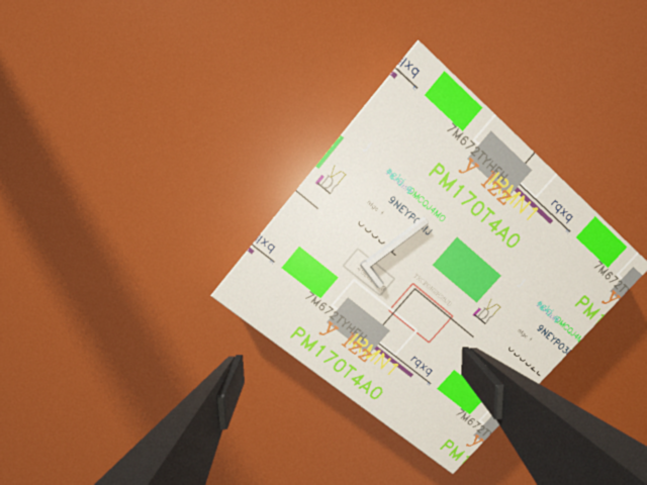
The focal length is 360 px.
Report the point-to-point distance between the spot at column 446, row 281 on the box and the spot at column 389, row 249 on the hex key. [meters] 0.046 m
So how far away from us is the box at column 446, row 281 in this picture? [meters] 0.241 m
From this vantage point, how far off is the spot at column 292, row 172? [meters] 0.255 m
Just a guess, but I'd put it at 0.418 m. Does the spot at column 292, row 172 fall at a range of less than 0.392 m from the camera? yes
